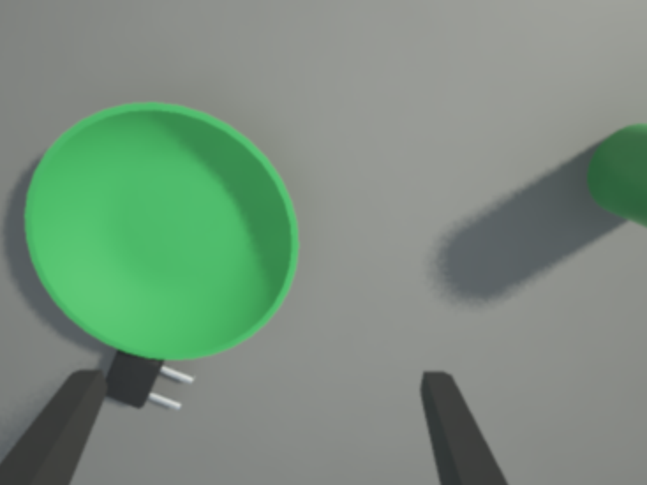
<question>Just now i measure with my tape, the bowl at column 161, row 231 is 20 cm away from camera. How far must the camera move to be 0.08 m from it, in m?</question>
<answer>0.12</answer>
